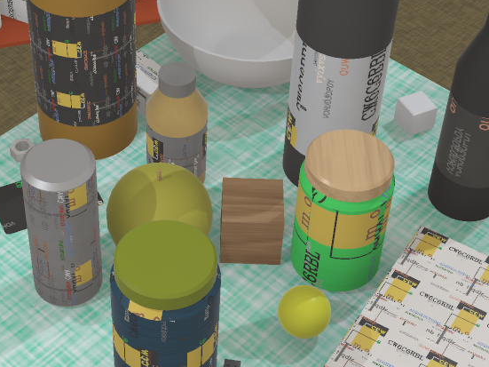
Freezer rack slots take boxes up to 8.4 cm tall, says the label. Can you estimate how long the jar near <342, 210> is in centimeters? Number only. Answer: 12.7
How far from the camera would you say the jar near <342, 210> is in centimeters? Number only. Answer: 82
